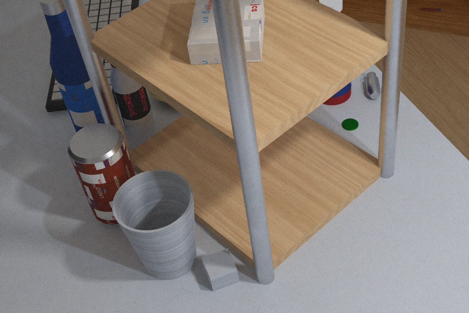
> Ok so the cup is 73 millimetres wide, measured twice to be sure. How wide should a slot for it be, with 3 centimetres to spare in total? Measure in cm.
10.3 centimetres
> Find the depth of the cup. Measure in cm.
72.1 centimetres
